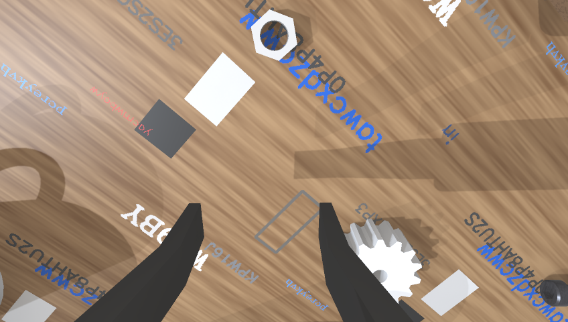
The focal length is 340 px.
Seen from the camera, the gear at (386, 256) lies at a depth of 181 mm.
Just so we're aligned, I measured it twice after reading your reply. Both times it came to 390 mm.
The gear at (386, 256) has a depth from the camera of 390 mm.
